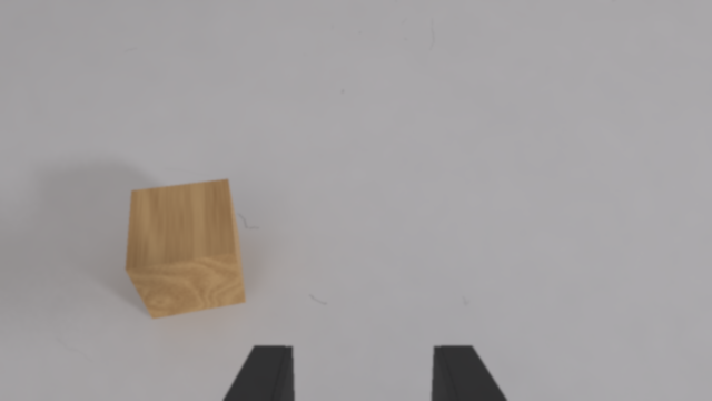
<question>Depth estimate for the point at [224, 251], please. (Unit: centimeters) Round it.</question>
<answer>15 centimetres.</answer>
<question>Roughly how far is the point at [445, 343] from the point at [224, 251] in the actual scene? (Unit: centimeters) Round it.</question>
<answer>9 centimetres.</answer>
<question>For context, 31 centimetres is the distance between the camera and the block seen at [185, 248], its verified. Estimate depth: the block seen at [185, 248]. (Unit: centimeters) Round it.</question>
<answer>31 centimetres.</answer>
